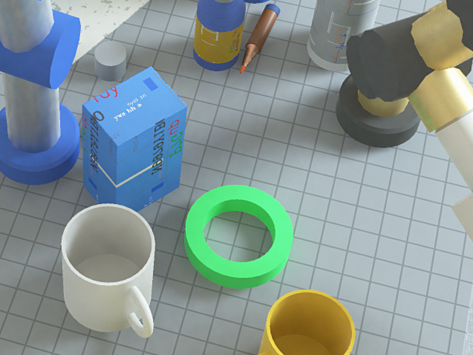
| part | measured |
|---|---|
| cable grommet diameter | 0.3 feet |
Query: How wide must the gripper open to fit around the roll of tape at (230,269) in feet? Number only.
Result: 0.4
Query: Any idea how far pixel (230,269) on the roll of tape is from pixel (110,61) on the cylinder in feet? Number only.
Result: 1
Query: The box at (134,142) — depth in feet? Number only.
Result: 4
